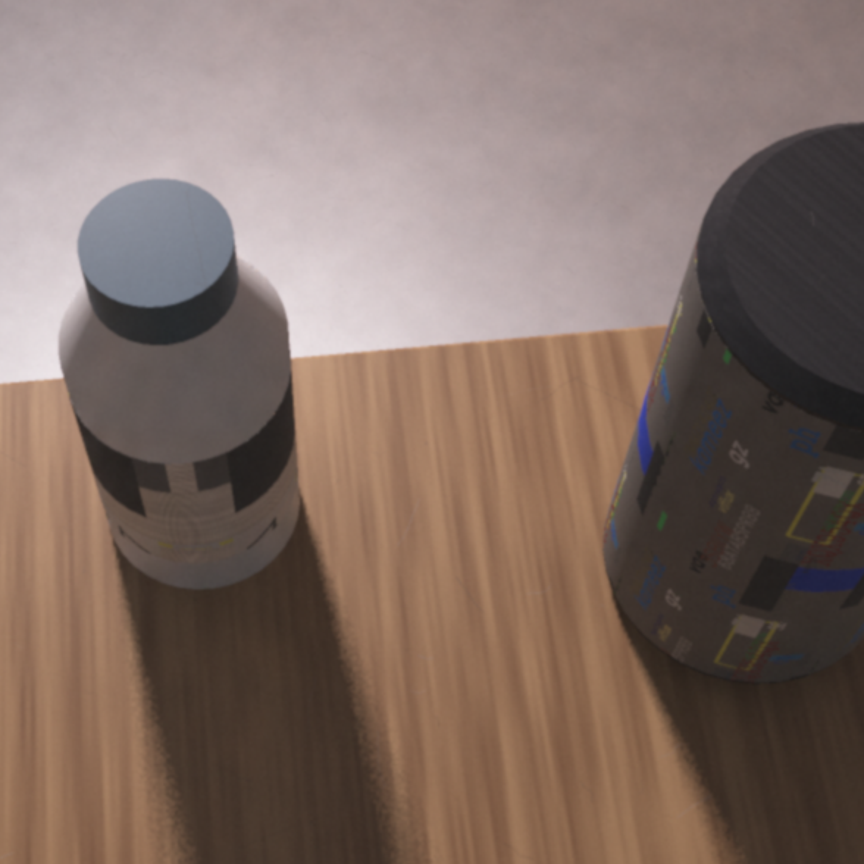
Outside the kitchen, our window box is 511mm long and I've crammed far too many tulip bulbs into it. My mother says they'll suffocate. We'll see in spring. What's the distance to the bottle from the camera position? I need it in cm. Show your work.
Physical size ≈ 4.6 cm
Edges: (68, 392), (291, 375)
Size in pixels = √((291 - 68)² + (392 - 375)²) = 224 px
Focal length ≈ 1560 px
Depth = focal length × physical size / size in pixels = 1560 × 4.6 / 224 = 32.0 cm
